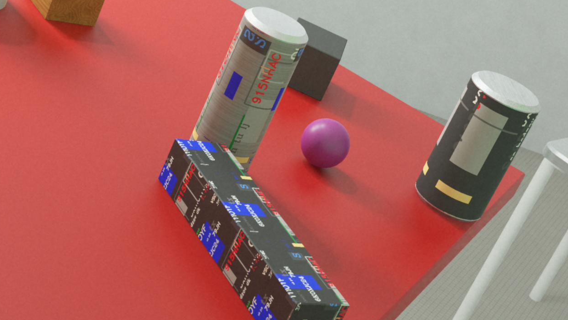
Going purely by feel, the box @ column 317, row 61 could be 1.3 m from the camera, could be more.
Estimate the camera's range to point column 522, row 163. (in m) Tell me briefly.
Looks like 3.807 m.
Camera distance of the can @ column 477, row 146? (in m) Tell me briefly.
Depth: 1.147 m.
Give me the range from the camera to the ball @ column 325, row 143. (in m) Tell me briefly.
Maybe 1.134 m.
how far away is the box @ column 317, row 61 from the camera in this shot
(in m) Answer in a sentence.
The box @ column 317, row 61 sits about 1.278 m away.
